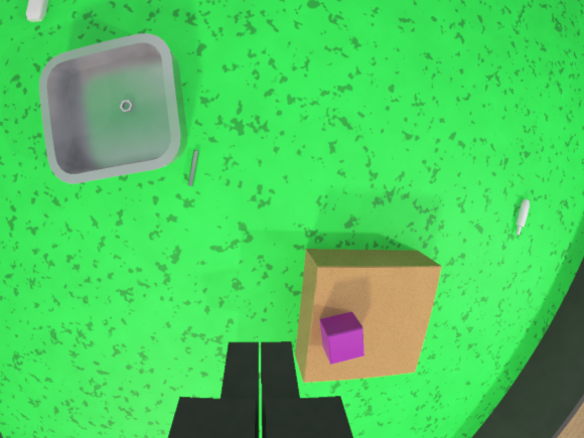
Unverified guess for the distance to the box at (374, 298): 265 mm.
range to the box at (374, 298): 297 mm
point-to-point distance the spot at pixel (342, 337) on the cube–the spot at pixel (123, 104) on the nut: 261 mm
